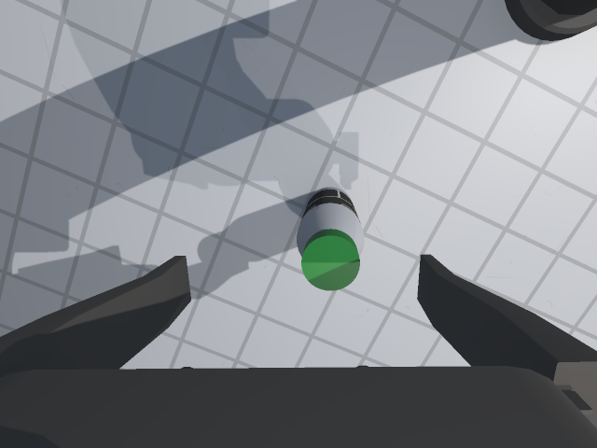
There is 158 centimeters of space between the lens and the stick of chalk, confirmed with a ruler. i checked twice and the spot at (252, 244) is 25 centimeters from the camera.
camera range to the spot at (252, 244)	25 centimeters
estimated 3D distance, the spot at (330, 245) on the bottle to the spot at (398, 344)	17 centimeters
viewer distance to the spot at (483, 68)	20 centimeters
